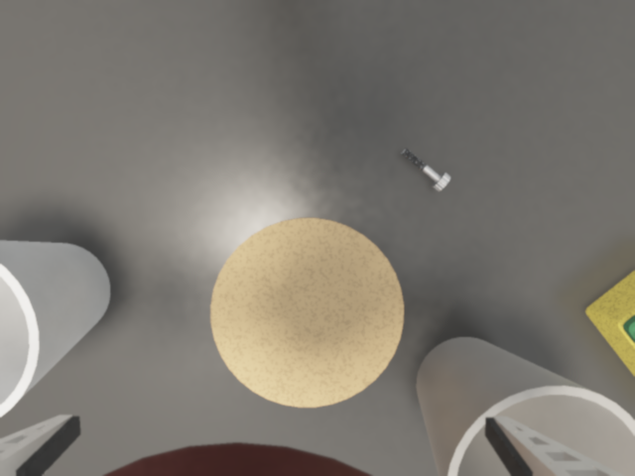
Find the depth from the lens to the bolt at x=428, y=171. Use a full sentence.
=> Relative to the camera, the bolt at x=428, y=171 sits at a depth of 0.221 m.
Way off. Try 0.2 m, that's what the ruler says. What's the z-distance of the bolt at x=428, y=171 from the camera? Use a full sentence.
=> The camera sees the bolt at x=428, y=171 at a depth of 0.2 m.
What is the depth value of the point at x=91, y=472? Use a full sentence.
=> Relative to the camera, the point at x=91, y=472 sits at a depth of 0.216 m.
